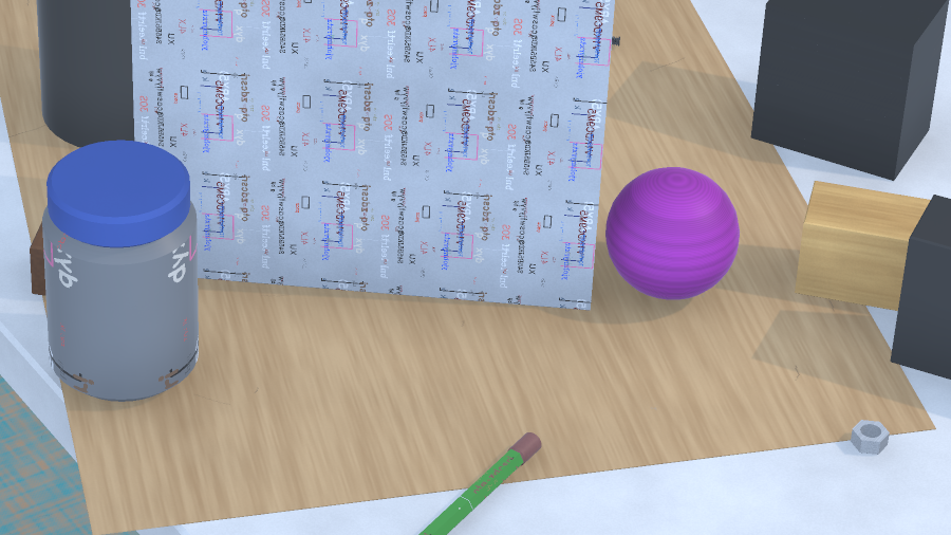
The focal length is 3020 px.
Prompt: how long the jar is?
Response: Approximately 10.6 cm.

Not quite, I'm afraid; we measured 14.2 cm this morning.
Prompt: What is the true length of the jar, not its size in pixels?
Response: 14.2 cm.

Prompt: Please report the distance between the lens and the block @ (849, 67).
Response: It's 181.3 cm away.

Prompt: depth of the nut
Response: Depth: 163.8 cm.

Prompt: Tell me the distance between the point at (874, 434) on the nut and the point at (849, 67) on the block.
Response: It comes to 27 cm.

